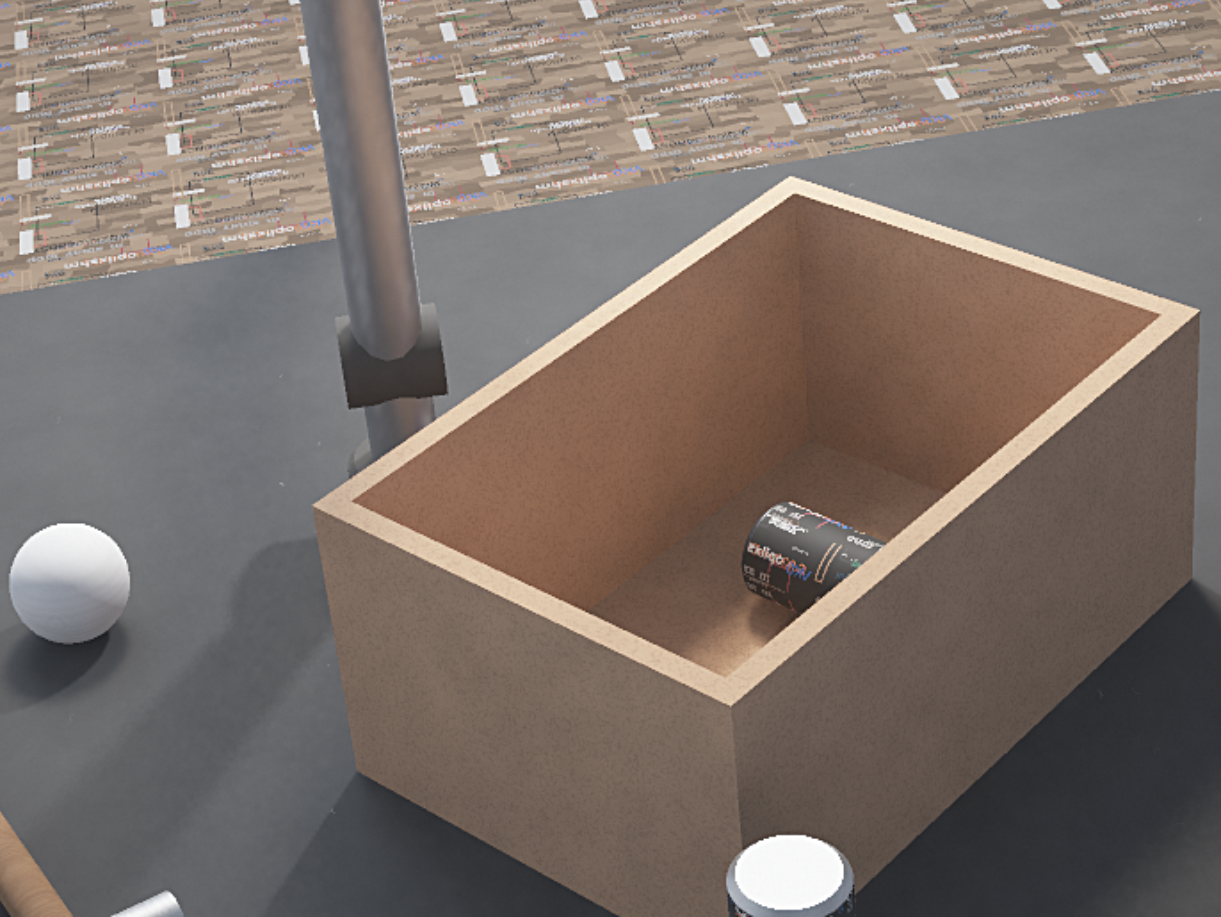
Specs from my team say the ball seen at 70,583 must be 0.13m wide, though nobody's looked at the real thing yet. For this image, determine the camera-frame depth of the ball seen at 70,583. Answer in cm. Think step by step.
Physical span ≈ 6.5 cm
Edges: (9, 583), (129, 583)
Span in the image = 129 - 9 = 120 px
Focal length ≈ 2890 px
Distance from the camera = focal length · physical span / span in the image = 2890 · 6.5 / 120 = 156.5 cm
